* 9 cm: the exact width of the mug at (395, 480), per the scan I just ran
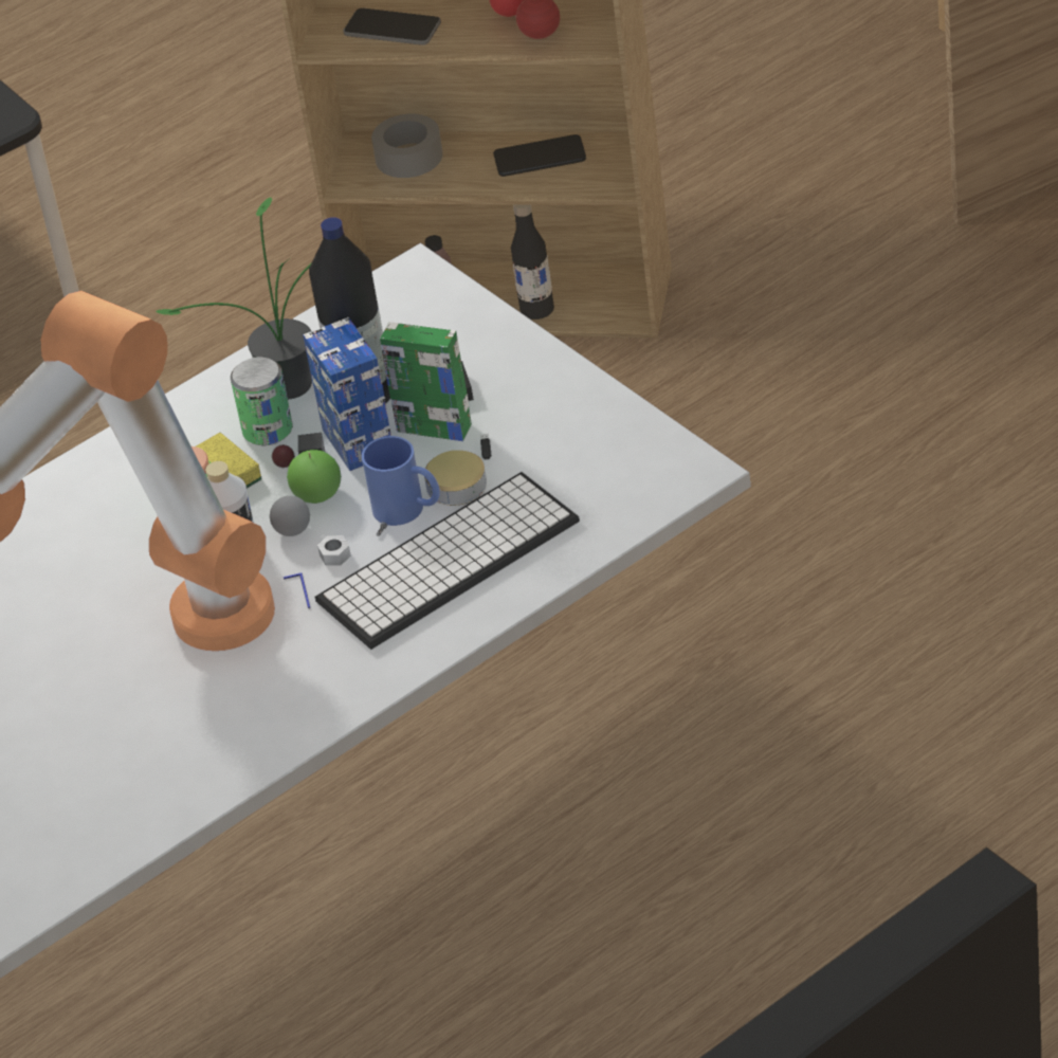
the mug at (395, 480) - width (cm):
9
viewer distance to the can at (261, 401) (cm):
518
